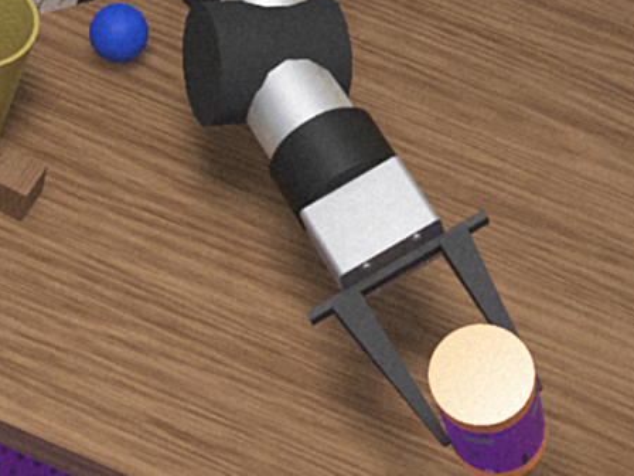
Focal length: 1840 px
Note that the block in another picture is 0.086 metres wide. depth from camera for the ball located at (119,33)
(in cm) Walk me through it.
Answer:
Real span ≈ 4.1 cm
Opposite edges: (89, 32), (147, 32)
Span in pixels = 147 − 89 = 58 px
Distance = focal length × real span / span in pixels = 1840 × 4.1 / 58 = 130.1 cm
